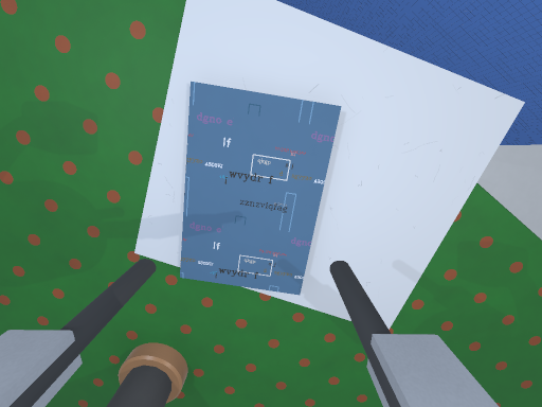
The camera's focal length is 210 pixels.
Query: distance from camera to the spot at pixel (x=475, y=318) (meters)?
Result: 0.287
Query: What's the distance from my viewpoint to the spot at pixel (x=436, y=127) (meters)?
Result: 0.226
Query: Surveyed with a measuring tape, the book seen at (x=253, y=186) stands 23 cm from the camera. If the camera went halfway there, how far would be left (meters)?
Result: 0.115
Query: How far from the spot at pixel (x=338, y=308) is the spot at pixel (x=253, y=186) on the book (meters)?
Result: 0.198
